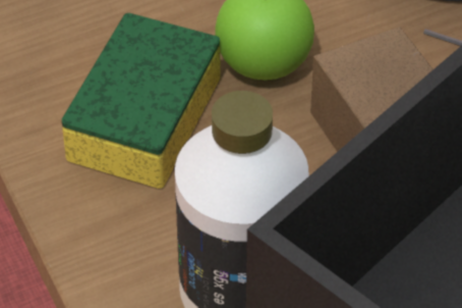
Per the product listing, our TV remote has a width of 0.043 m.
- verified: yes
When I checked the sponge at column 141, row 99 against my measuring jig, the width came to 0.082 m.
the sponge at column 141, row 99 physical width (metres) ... 0.082
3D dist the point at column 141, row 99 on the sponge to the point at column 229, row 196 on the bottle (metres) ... 0.185
